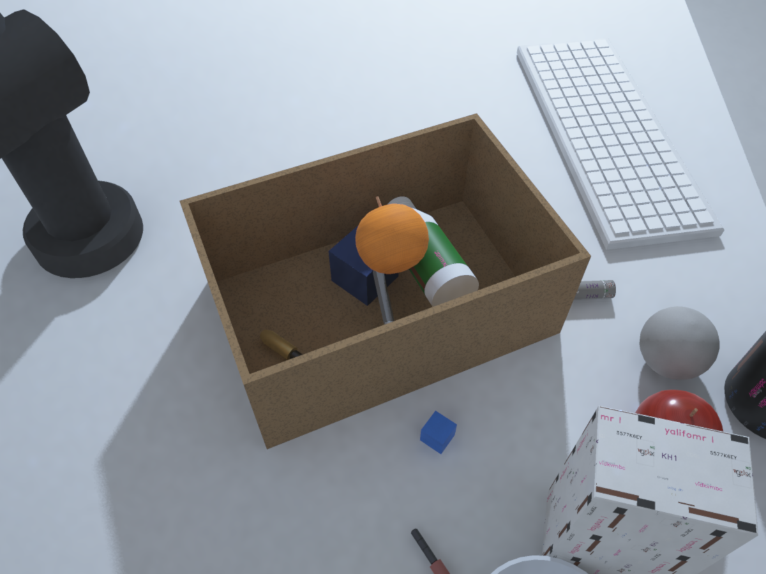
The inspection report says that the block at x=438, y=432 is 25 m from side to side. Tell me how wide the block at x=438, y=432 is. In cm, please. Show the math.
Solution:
25 m can't be right, so I'll go by the picture.
Depth ~ 56.2 cm
Edge pixels: (425, 423), (450, 440)
Size in pixels = sqrt((450 - 425)**2 + (440 - 423)**2) = 30 px
Focal length ~ 660 px
Real size = depth * size in pixels / focal length = 56.2 * 30 / 660 = 2.6 cm
